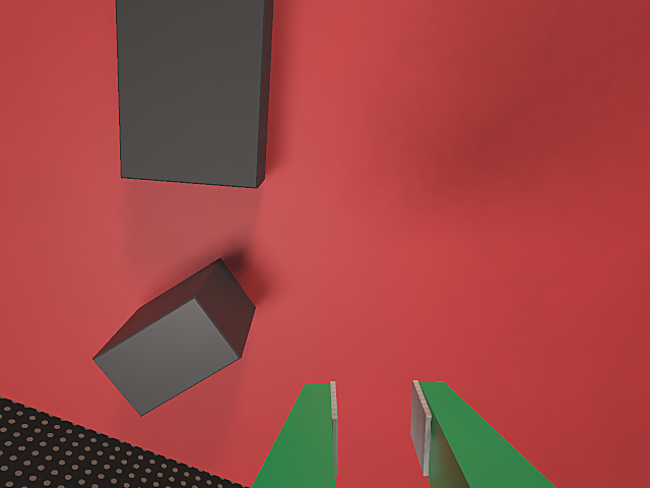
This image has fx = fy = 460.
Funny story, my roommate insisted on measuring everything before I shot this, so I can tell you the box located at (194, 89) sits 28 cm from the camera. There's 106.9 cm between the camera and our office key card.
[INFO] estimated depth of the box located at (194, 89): 28 cm
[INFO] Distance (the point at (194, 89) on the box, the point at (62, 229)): 16.7 cm
